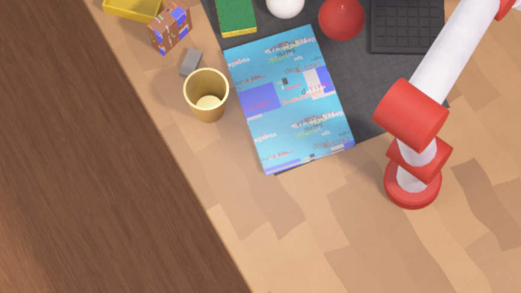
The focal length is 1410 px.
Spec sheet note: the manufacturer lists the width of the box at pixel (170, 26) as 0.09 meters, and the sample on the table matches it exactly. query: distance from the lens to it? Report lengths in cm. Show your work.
Actual size ≈ 9.0 cm (from the question)
Endpoints: (151, 44), (189, 8)
Size in the image = √((189 − 151)² + (44 − 8)²) = 52 px
Depth = focal length × actual size / size in the image = 1410 × 9.0 / 52 = 244.0 cm
